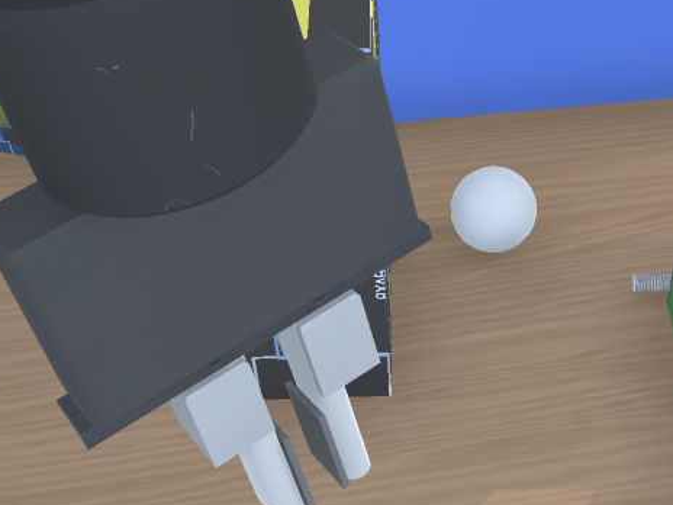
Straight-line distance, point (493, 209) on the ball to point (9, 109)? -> That's roughly 0.317 meters.
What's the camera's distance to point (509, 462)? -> Around 0.509 meters.
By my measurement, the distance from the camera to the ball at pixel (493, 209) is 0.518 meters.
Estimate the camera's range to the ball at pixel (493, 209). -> From what you told me, 0.518 meters.
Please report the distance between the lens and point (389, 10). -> It's 0.563 meters away.
